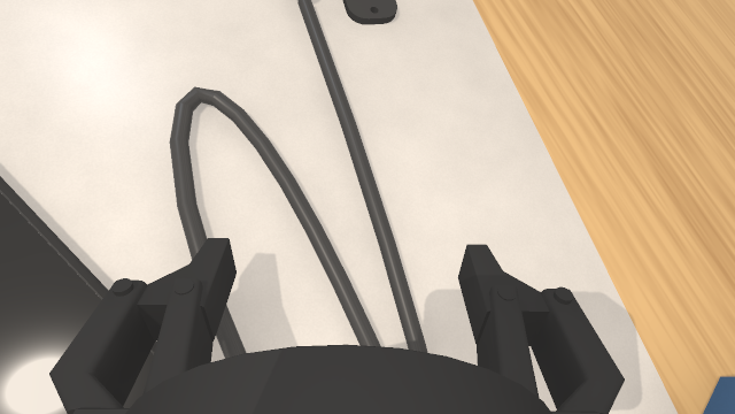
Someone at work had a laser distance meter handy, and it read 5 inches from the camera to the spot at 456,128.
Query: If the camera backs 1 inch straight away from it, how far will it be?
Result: 6 inches
